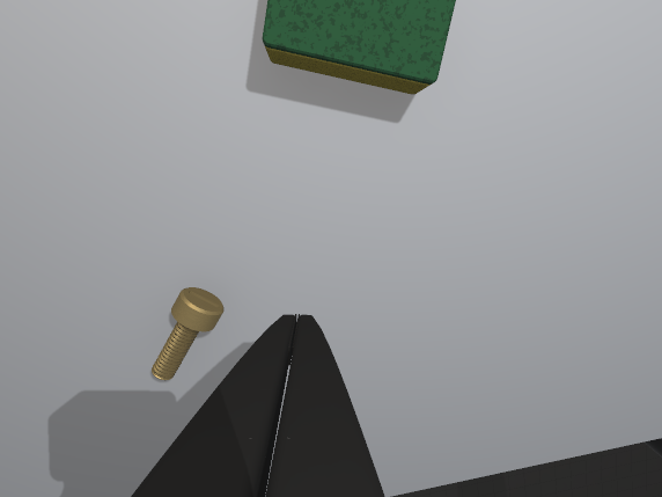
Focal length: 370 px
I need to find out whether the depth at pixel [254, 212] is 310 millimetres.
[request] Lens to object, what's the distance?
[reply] approx. 250 millimetres
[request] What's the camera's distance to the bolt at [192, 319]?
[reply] approx. 233 millimetres
